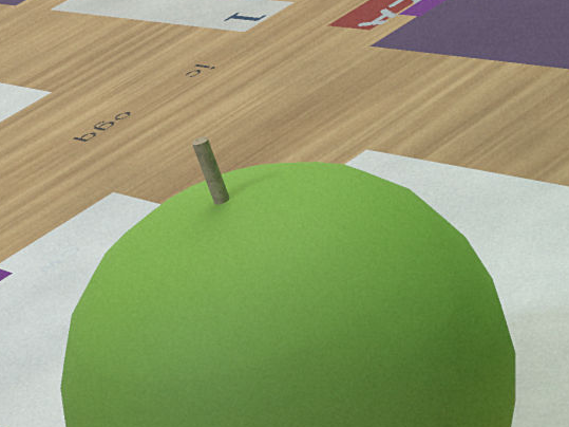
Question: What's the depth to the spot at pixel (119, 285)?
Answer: 26.4 cm.

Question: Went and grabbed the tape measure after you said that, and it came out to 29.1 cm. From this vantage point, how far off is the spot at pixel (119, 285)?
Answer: 29.1 cm.

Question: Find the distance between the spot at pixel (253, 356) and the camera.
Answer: 27.3 cm.

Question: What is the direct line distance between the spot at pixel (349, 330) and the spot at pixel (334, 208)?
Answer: 2.4 cm.

